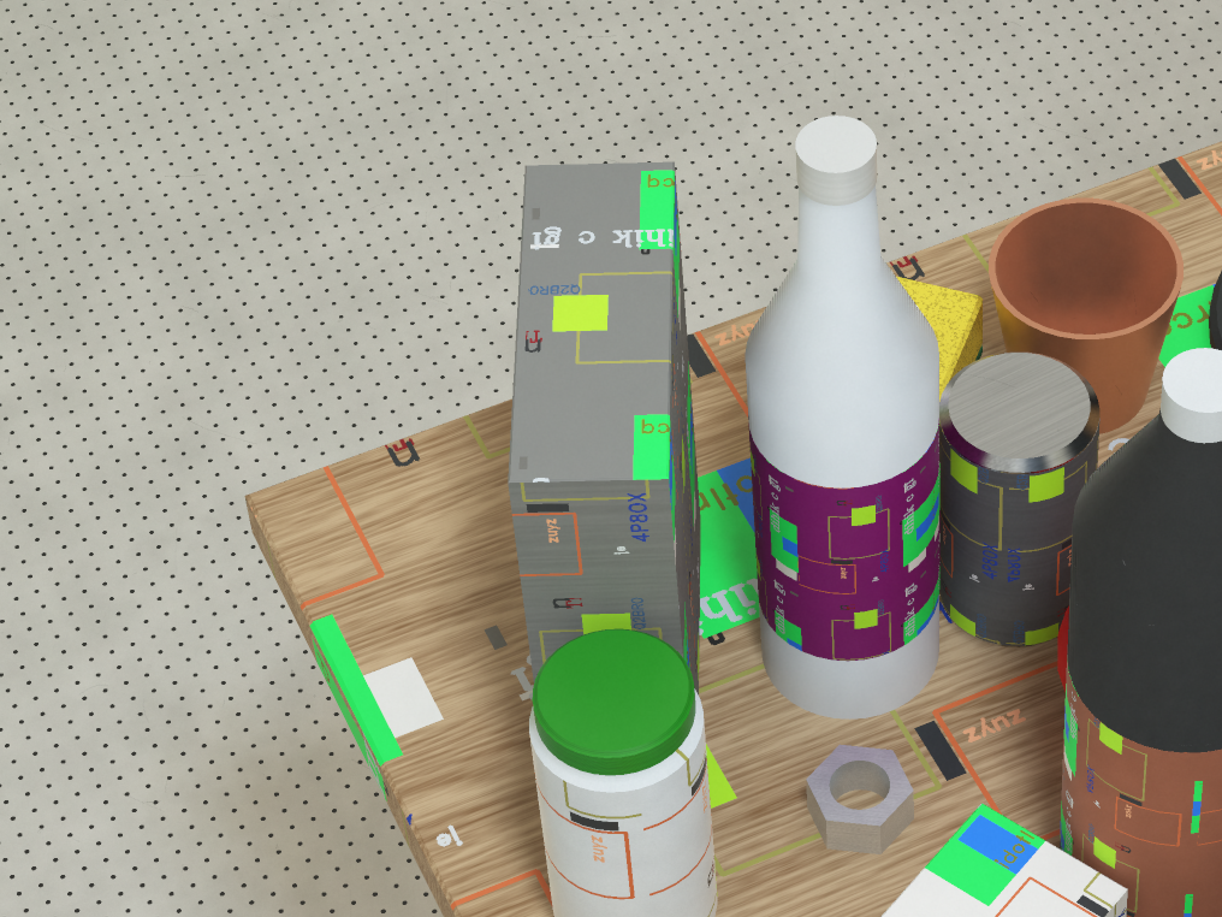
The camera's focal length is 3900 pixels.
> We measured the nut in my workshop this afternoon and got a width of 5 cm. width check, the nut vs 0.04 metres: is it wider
Yes.
